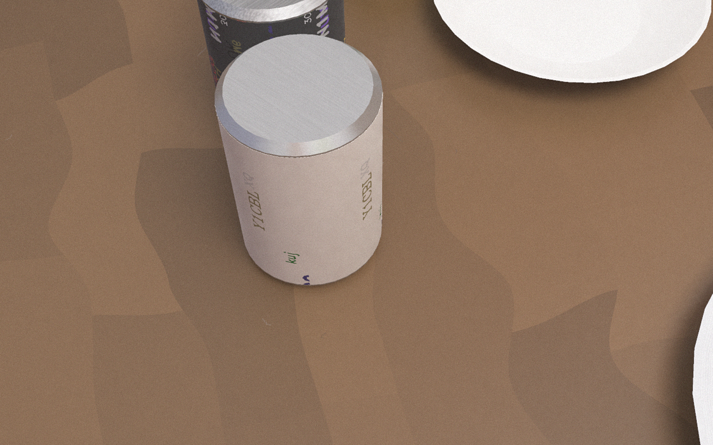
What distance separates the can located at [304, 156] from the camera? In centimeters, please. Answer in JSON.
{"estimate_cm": 36.6}
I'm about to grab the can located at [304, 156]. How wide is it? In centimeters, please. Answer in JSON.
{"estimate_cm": 7}
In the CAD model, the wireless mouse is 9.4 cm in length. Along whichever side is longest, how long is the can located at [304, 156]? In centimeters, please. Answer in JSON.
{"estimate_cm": 12.5}
